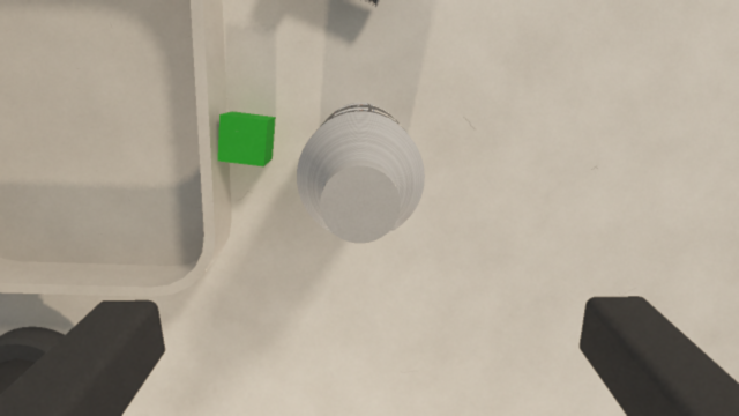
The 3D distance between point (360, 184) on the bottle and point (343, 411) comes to 27.7 centimetres.
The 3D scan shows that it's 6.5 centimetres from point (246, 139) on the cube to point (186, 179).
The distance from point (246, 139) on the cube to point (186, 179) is 6.5 centimetres.
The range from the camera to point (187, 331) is 36.2 centimetres.
